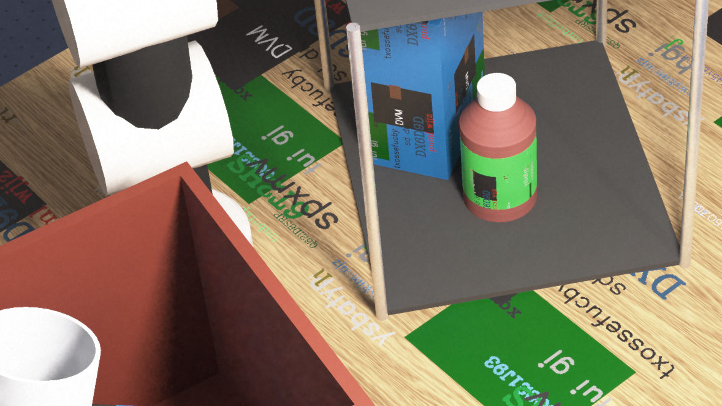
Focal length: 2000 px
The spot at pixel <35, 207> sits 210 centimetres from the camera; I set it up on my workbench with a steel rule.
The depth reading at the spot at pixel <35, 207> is 210 centimetres.
